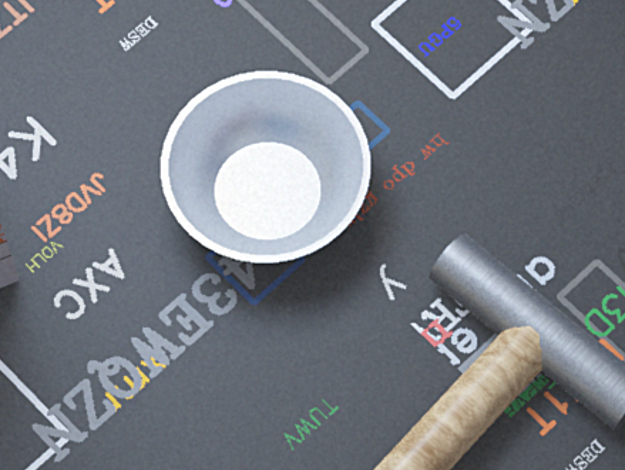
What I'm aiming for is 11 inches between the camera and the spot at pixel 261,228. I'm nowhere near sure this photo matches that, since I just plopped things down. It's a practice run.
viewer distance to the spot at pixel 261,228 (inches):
44.3
